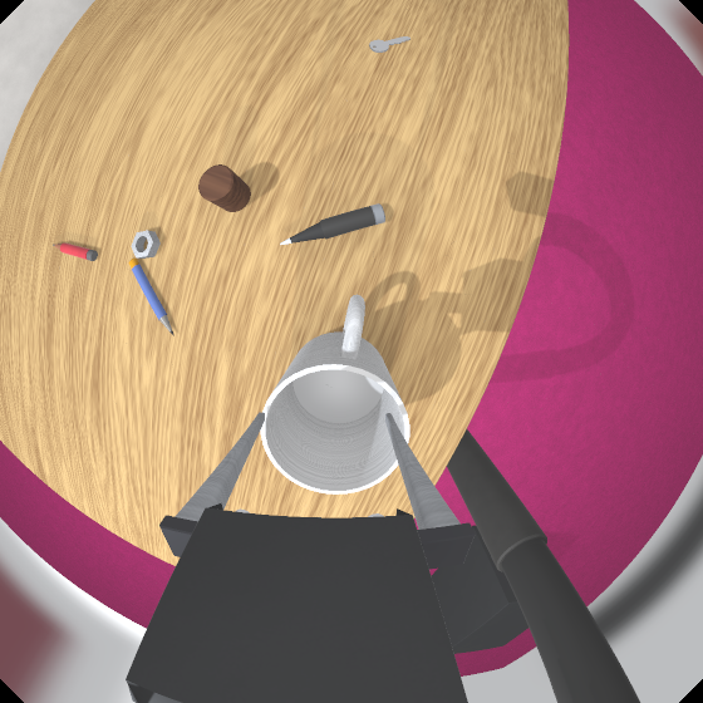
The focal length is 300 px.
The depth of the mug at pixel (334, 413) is 10.9 in.
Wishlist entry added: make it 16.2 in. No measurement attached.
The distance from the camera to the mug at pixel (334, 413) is 10.9 in.
